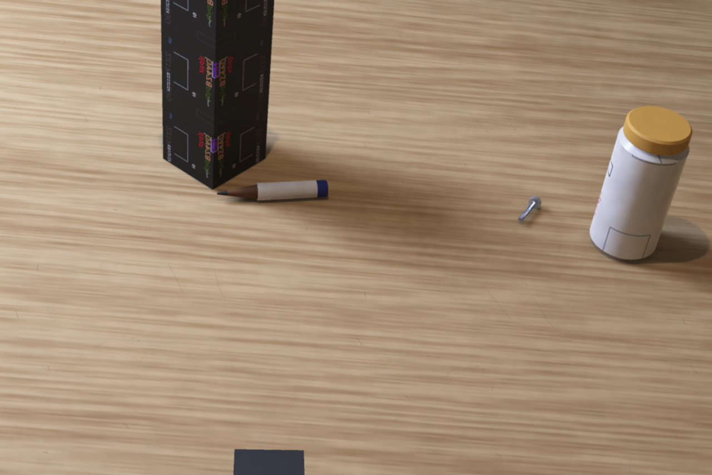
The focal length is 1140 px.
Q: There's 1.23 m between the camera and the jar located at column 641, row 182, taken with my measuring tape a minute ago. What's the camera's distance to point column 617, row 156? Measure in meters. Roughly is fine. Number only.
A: 1.24
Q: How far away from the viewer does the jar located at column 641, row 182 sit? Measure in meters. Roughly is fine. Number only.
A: 1.23
